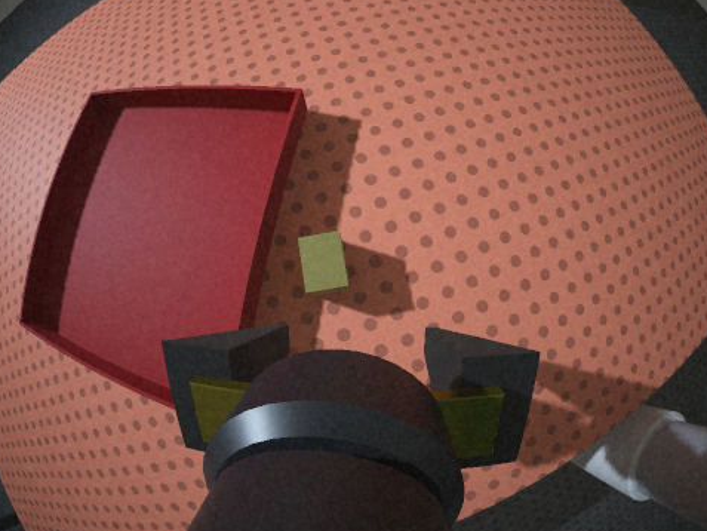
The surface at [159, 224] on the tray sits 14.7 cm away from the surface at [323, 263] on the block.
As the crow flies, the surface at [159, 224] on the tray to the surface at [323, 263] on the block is 14.7 cm.
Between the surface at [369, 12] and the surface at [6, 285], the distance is 51.2 cm.
